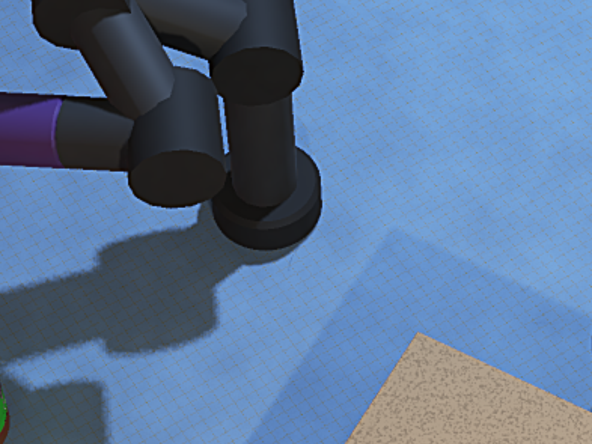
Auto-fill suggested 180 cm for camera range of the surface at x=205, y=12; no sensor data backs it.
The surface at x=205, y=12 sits 148 cm from the camera.
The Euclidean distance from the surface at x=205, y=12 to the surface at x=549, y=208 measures 34 cm.
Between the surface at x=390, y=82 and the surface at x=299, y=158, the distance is 12 cm.
